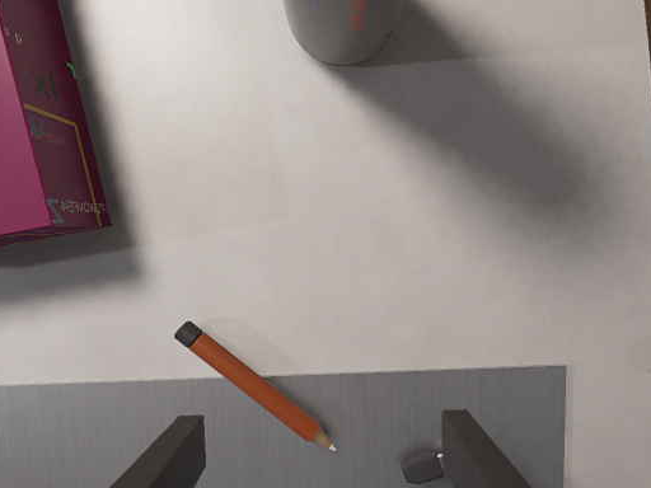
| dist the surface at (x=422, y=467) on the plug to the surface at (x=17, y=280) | 22.5 centimeters. |
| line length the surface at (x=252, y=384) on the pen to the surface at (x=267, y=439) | 3.6 centimeters. |
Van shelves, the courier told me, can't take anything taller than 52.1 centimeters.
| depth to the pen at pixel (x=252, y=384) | 18.9 centimeters. |
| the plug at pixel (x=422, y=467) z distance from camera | 19.2 centimeters. |
